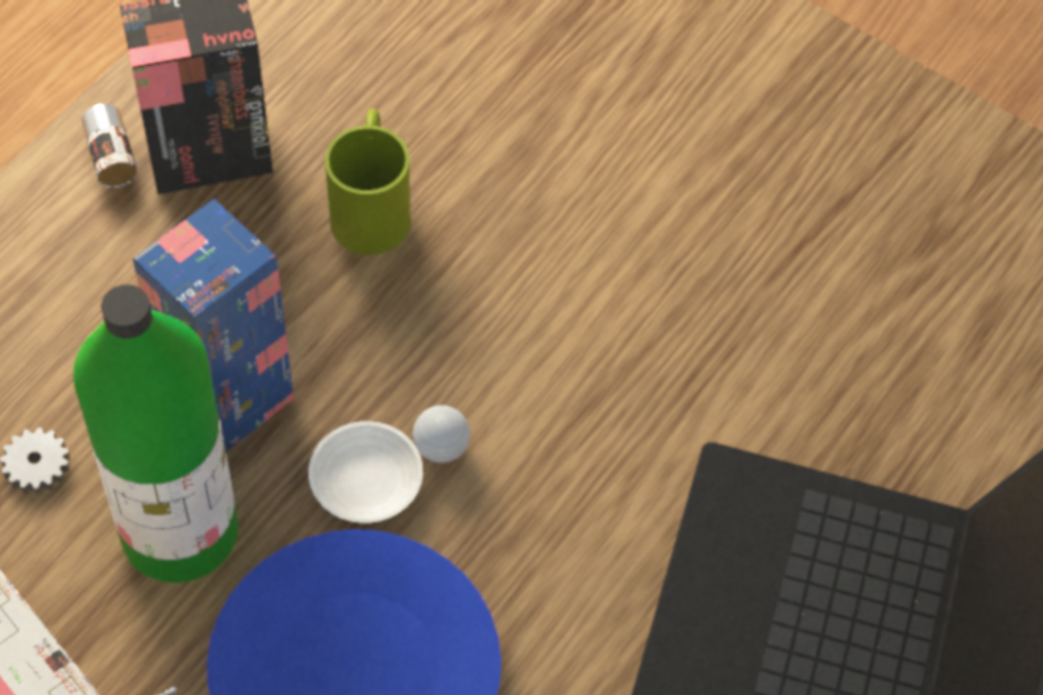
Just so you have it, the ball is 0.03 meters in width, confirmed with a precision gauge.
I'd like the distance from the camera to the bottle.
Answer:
About 1.04 meters
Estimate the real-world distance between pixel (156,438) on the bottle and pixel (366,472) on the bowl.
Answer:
About 0.2 meters
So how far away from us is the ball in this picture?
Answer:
About 1.2 meters
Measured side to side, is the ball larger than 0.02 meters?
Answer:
Yes
